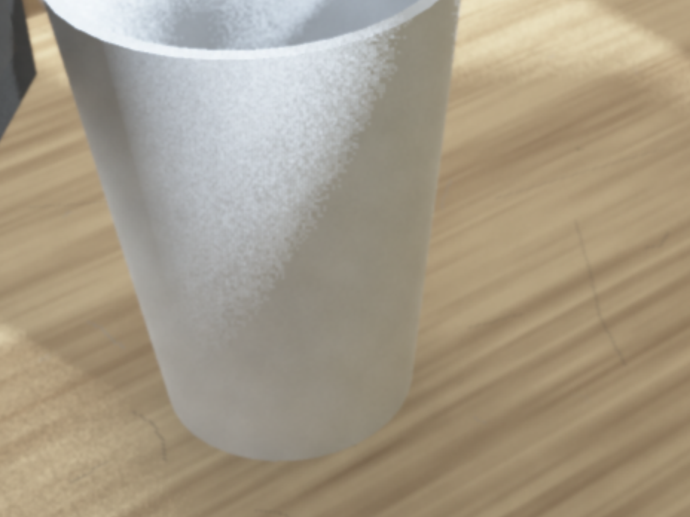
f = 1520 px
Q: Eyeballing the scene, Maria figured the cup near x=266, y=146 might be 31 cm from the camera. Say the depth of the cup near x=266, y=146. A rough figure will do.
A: 27 cm
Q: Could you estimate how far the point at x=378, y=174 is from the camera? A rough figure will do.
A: 29 cm
